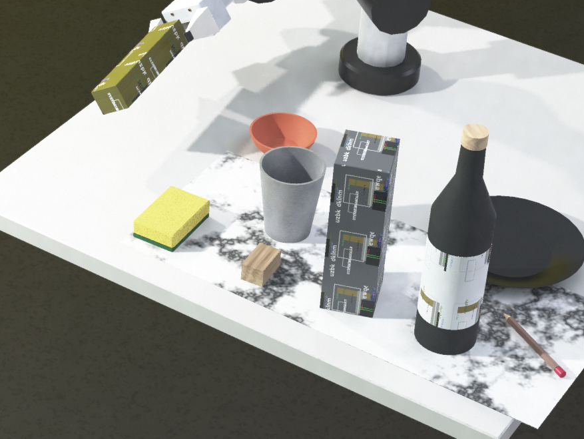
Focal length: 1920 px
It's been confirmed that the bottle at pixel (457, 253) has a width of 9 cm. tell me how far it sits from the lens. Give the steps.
Physical size ≈ 9.0 cm (your figure)
Opposite edges: (427, 234), (492, 244)
Size in pixels = √((492 − 427)² + (244 − 234)²) = 66 px
Distance = focal length × physical size / size in pixels = 1920 × 9.0 / 66 = 261.8 cm
